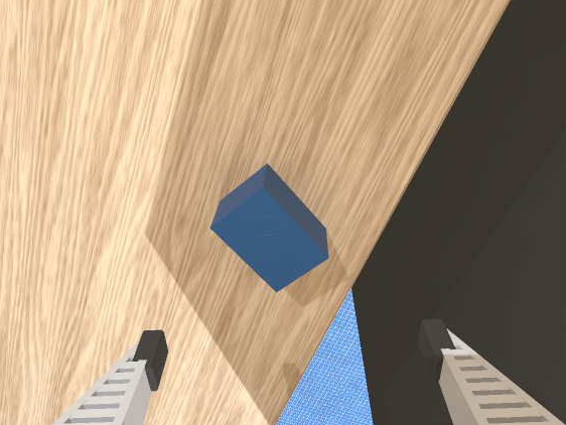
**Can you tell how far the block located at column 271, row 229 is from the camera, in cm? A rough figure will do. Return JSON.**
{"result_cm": 22}

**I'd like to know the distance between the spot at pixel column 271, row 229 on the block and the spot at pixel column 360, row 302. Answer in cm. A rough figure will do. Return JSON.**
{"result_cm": 78}

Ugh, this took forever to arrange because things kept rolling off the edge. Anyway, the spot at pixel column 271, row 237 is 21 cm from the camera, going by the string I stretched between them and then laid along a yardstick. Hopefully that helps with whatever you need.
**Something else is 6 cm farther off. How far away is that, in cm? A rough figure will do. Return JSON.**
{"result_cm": 27}

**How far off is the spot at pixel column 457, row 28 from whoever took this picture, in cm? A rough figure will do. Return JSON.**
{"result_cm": 19}

